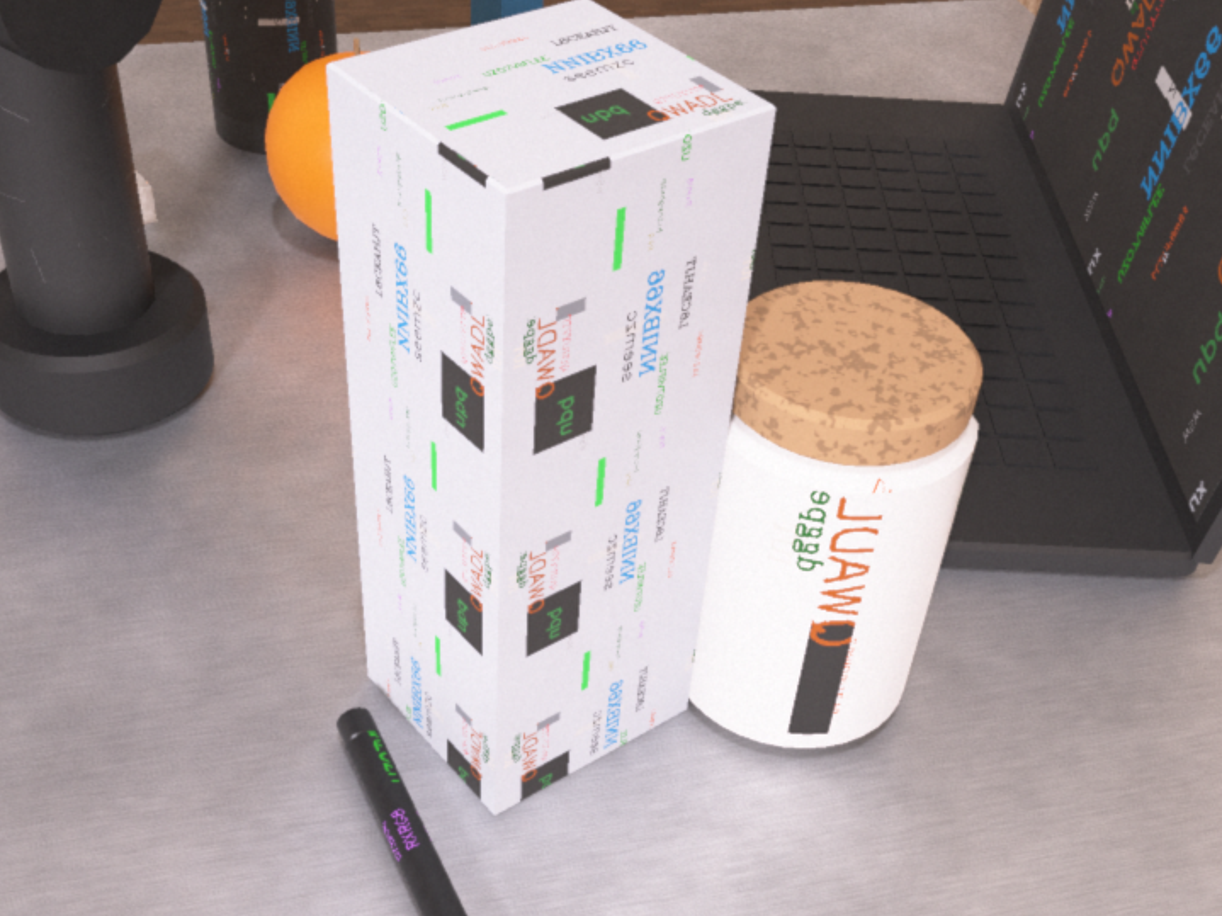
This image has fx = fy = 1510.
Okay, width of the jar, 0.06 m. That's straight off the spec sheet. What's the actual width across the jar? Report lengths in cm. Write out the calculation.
Actual span = 6.0 cm (your figure)
Answer: 6.0 cm
